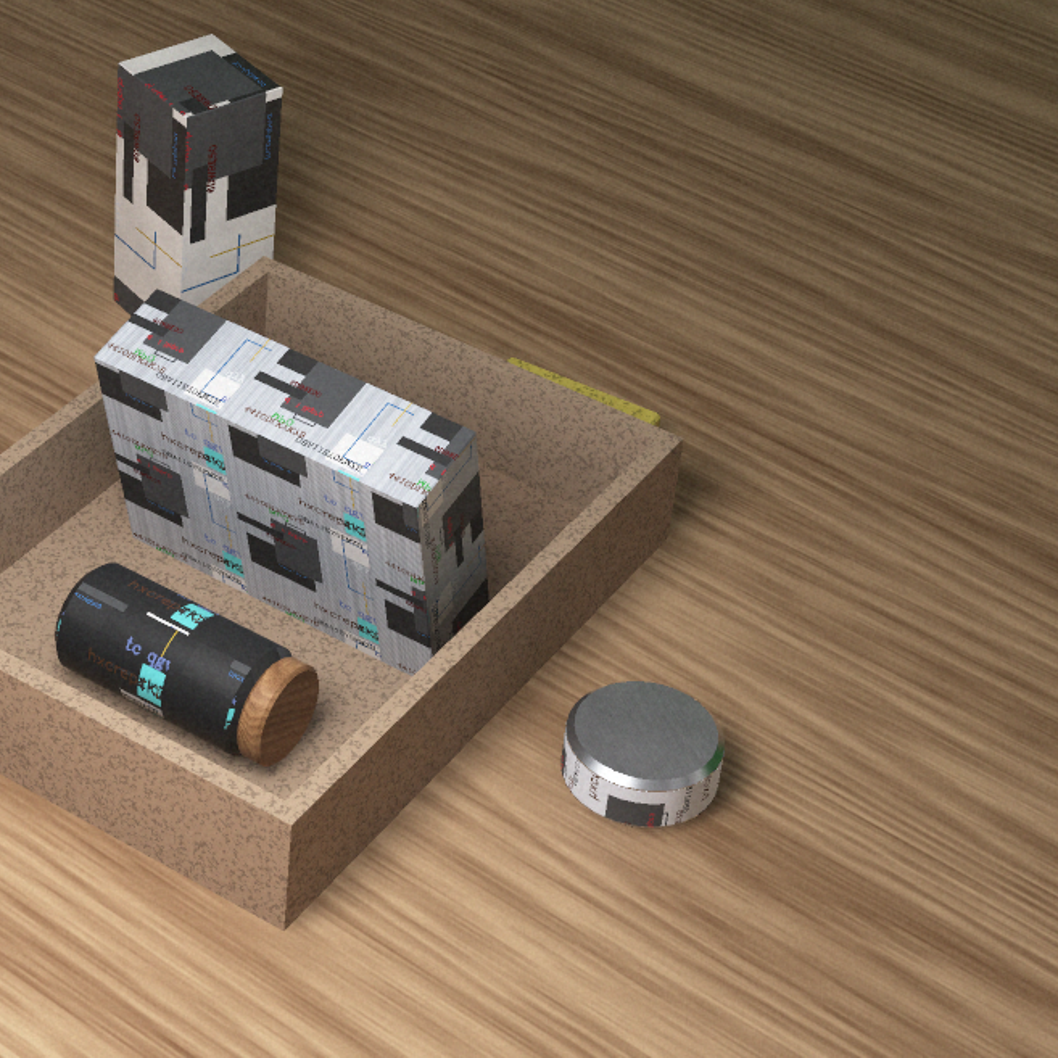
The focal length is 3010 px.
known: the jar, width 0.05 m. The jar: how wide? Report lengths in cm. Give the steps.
Real size = 5.0 cm, as given
No estimate is needed, so the answer is 5.0 cm.
